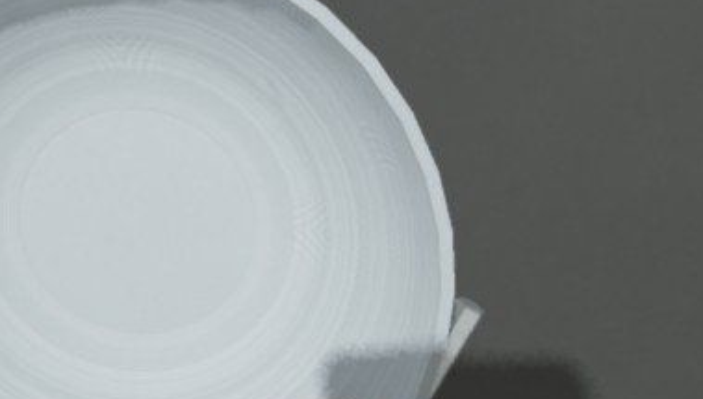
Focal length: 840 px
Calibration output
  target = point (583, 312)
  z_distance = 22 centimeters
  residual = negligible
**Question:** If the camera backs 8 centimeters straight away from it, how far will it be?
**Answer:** 30 centimeters

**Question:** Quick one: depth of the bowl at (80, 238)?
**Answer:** about 20.3 centimeters

